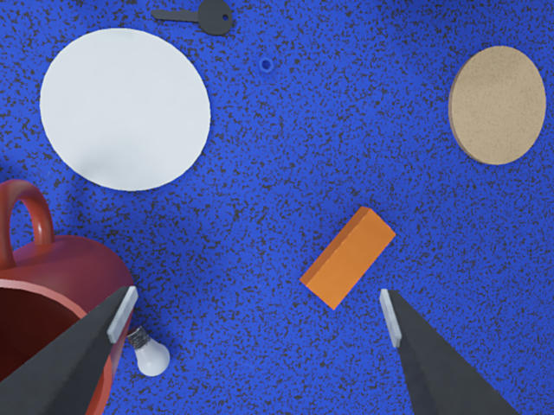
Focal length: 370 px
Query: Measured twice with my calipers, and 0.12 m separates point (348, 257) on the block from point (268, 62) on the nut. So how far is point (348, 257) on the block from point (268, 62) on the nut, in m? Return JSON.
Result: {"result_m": 0.12}
